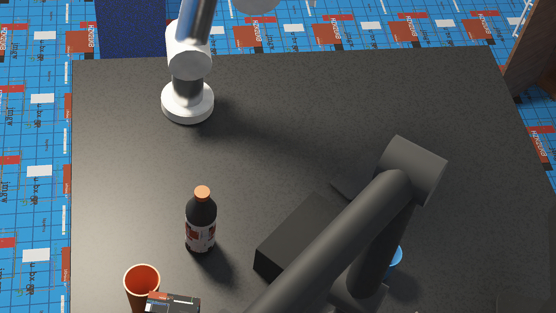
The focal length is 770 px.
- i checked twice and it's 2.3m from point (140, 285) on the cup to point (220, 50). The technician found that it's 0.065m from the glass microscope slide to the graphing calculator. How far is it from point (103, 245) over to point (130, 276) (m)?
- About 0.2m.
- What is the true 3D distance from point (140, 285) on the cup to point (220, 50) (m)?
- 2.3m.
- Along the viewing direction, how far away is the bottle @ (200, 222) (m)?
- About 1.9m.
